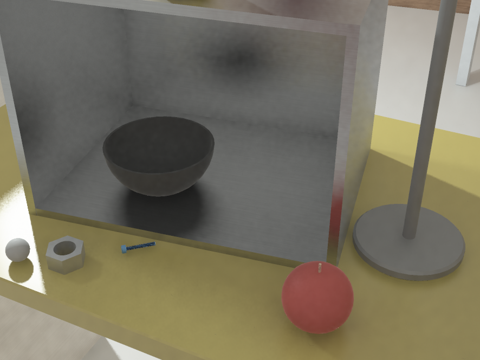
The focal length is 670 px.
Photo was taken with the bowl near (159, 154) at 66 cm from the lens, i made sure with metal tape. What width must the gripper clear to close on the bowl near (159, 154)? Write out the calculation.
Depth = 66.0 cm (your figure)
Endpoints: (104, 156), (212, 156)
Span in pixels = 212 - 104 = 108 px
Actual span = depth · span in pixels / focal length = 66.0 · 108 / 670 = 10.6 cm
